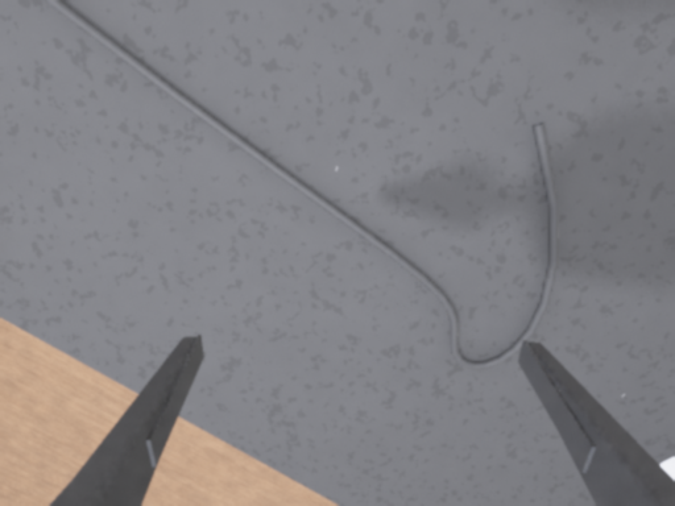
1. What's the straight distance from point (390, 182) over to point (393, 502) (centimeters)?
32.9 centimetres
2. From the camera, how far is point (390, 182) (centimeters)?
29 centimetres
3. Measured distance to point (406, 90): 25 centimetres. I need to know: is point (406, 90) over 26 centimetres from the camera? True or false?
false
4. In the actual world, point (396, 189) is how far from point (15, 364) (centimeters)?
162.5 centimetres
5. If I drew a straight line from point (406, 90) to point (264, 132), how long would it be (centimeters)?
8.9 centimetres
